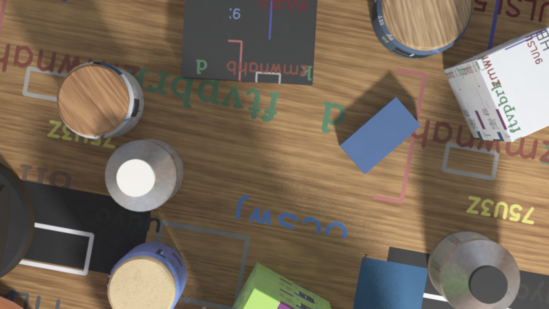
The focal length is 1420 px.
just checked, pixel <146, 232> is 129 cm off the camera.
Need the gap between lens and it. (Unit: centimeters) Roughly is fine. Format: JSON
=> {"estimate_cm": 129}
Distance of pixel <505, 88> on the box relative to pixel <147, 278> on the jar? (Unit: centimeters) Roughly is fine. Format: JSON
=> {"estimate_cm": 33}
